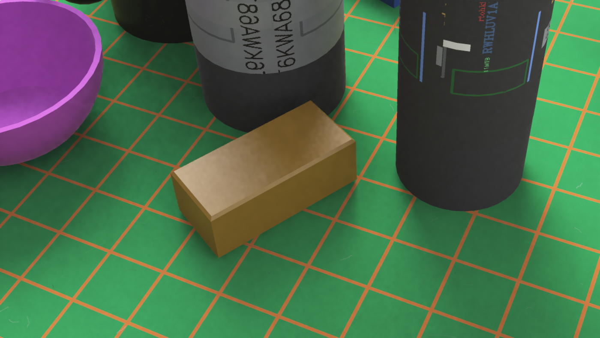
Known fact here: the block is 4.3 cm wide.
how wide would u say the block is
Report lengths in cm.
4.3 cm.
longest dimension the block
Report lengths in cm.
8.2 cm.
